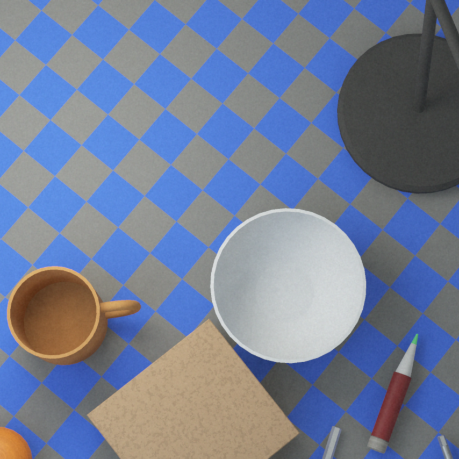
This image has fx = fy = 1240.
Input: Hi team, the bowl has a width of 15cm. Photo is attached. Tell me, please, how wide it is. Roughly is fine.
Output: 15cm
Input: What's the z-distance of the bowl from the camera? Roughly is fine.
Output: 125cm
